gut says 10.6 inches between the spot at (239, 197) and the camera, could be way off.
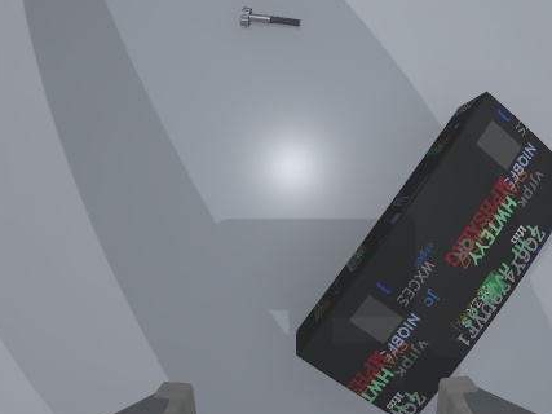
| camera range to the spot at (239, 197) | 7.9 inches |
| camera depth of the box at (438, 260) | 6.3 inches |
